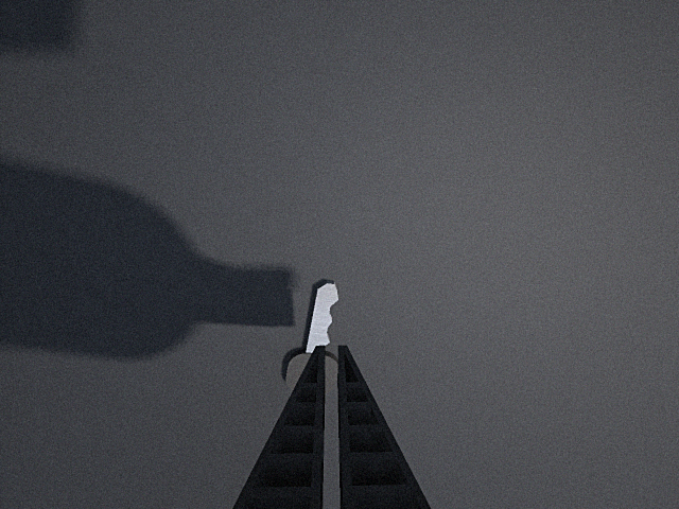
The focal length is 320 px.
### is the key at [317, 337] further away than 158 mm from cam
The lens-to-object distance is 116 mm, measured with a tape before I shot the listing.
no

